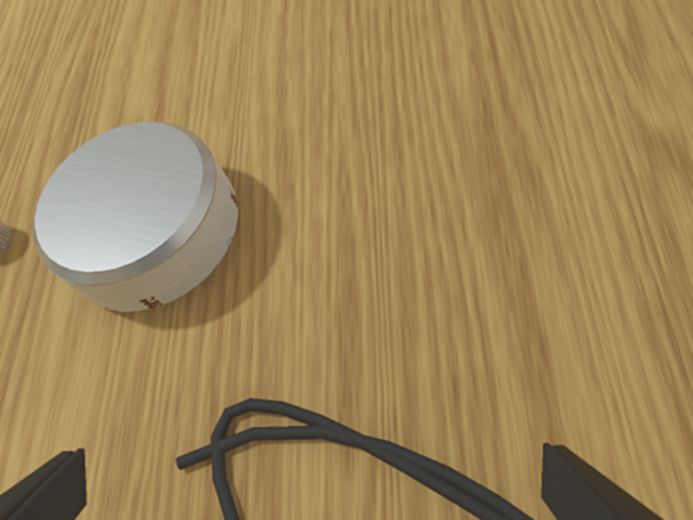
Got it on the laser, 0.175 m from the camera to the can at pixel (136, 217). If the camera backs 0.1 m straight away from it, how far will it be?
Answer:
0.275 m.
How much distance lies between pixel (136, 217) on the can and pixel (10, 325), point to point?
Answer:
0.064 m.
